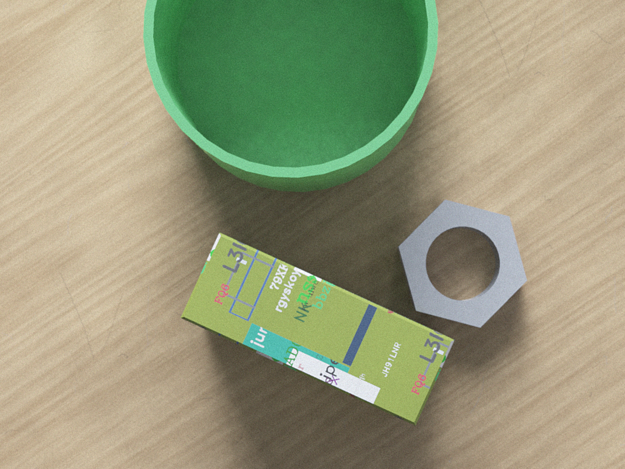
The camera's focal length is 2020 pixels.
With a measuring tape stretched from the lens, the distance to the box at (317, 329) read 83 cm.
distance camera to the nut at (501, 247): 91.8 cm
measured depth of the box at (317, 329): 83 cm
